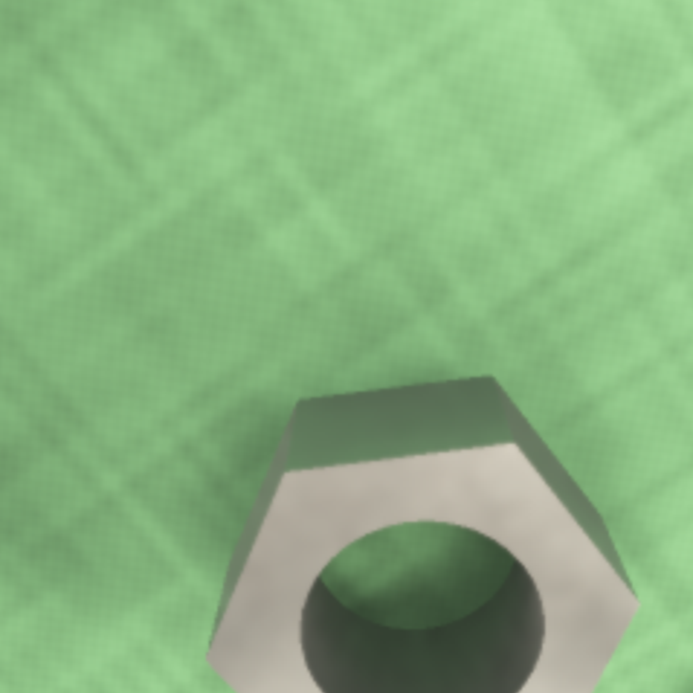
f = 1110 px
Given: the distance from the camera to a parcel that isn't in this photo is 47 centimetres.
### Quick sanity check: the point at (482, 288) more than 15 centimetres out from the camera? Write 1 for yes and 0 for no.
0

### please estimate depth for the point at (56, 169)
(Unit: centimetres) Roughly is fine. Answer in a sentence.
The camera depth at the point at (56, 169) is 12 centimetres.

